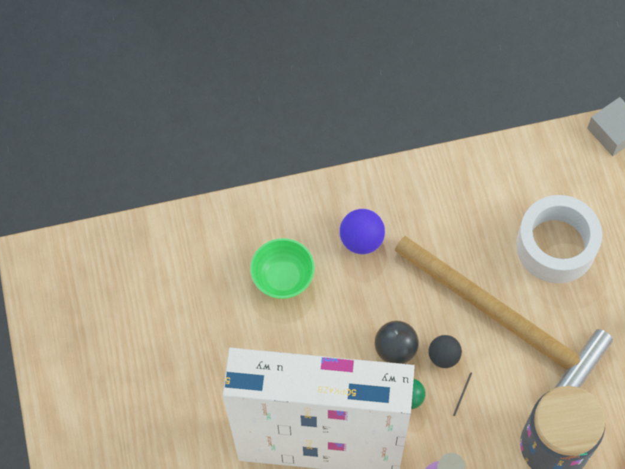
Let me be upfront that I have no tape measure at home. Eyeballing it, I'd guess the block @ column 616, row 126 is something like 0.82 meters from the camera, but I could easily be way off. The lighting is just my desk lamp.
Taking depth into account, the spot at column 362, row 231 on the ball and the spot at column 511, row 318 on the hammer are 0.22 meters apart.
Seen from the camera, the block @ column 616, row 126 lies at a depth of 1.86 meters.
